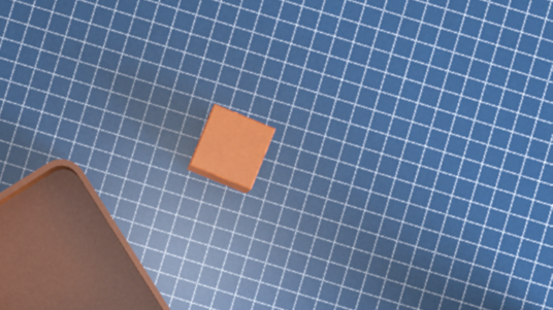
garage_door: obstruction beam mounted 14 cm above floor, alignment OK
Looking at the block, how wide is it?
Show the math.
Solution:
Distance ~ 107.0 cm
Opposite edges: (200, 136), (261, 161)
Apparent span = sqrt((261 - 200)**2 + (161 - 136)**2) = 66 px
Focal length ~ 1520 px
Real span = distance * apparent span / focal length = 107.0 * 66 / 1520 = 4.6 cm
